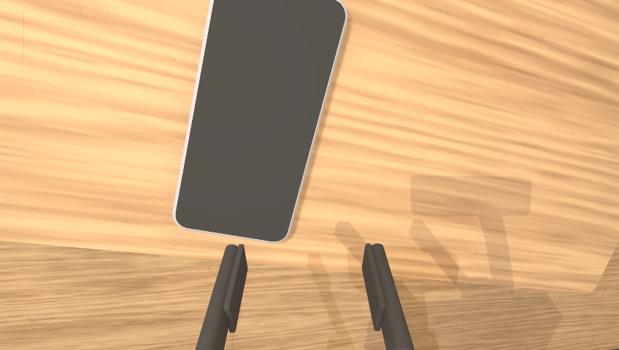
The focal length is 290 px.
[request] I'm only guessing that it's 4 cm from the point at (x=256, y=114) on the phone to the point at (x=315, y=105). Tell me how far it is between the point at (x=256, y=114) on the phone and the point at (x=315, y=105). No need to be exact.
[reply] 3 cm
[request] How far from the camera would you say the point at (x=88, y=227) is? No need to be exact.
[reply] 17 cm
